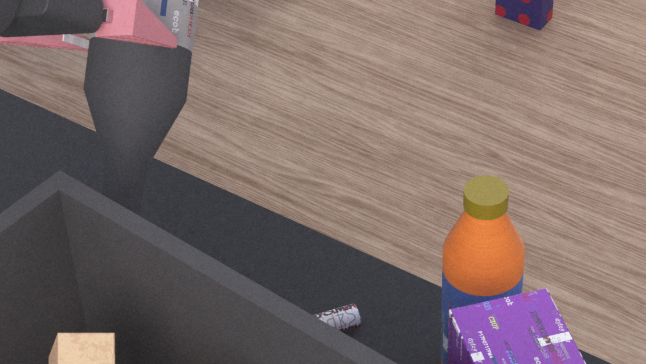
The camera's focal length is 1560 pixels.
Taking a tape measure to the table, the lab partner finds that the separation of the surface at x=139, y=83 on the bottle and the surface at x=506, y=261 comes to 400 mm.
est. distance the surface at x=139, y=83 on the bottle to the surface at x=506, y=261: 400 mm
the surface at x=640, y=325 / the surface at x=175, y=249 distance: 2010 mm
